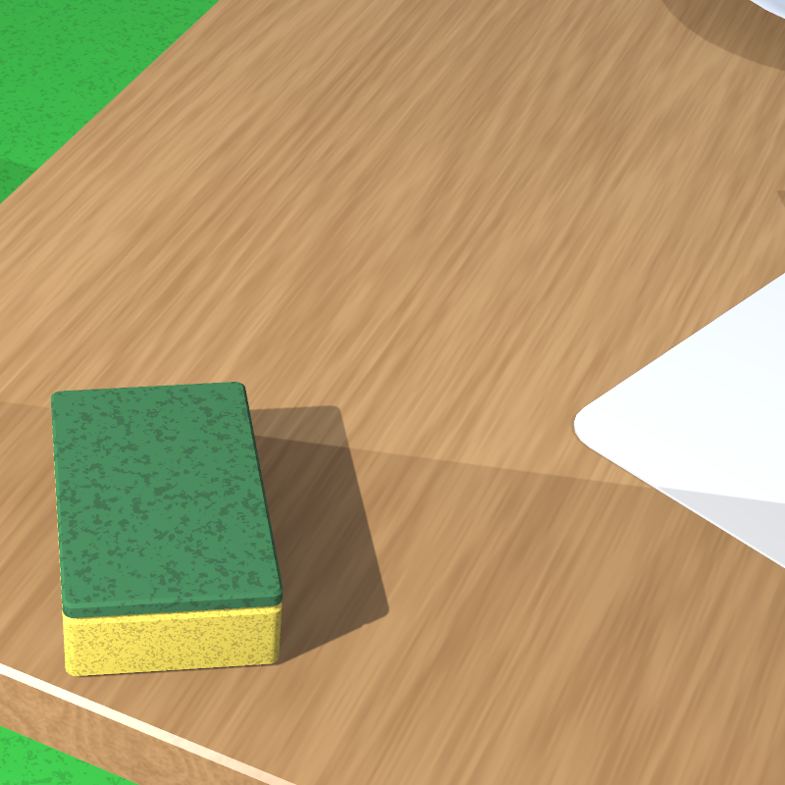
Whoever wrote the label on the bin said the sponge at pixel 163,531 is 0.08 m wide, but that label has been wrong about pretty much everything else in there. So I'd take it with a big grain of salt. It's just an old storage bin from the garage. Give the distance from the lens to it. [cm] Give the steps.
Actual size ≈ 6.5 cm
Opposite edges: (57, 534), (270, 522)
Size in the image = √((270 − 57)² + (534 − 522)²) = 213 px
Focal length ≈ 1820 px
Distance = focal length × actual size / size in the image = 1820 × 6.5 / 213 = 55.5 cm
